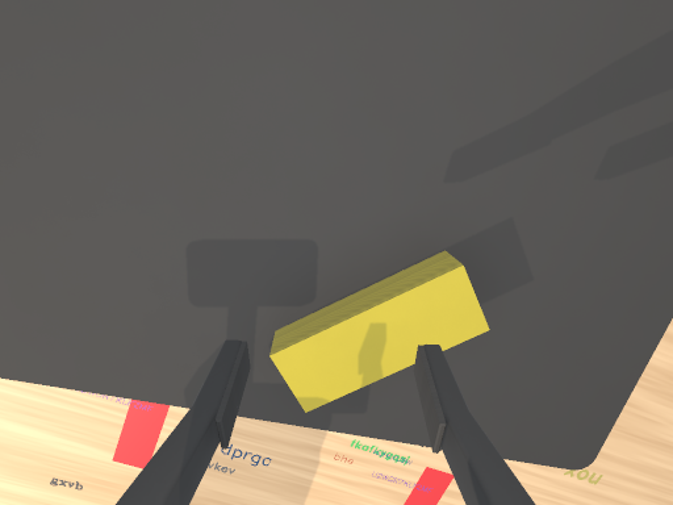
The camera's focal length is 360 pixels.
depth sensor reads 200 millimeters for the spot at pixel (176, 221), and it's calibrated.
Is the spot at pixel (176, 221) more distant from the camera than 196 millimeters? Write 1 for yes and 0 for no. 1
